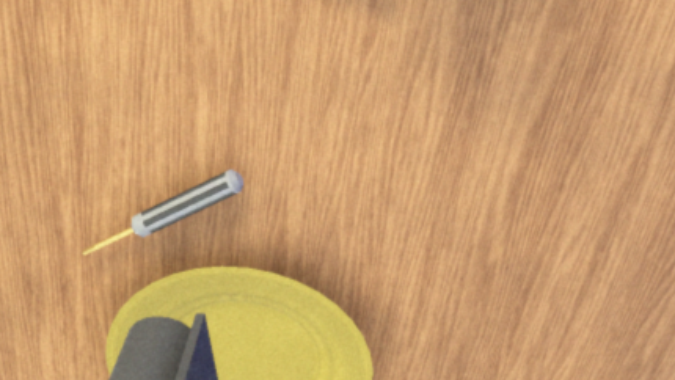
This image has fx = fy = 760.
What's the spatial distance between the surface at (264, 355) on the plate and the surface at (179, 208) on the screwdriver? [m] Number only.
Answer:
0.128
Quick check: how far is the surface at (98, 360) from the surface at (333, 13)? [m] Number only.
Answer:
0.29
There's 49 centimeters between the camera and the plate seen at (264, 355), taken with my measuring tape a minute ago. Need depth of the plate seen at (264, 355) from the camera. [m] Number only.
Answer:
0.49
